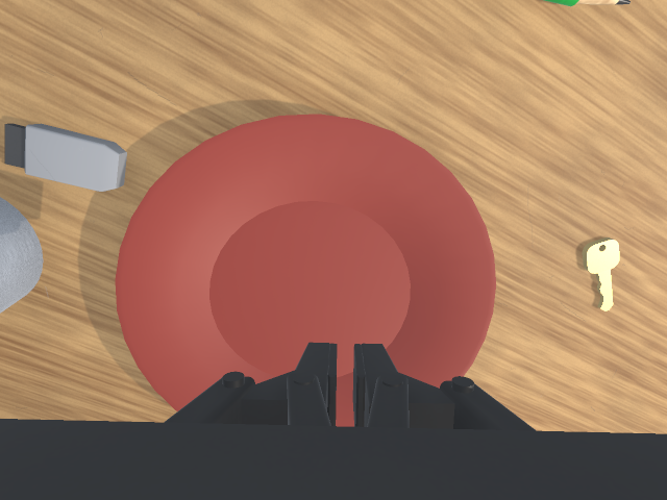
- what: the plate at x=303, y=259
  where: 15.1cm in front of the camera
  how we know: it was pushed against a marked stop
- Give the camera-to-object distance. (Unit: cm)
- 15.1cm
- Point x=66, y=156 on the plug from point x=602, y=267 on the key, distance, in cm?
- around 20.2cm
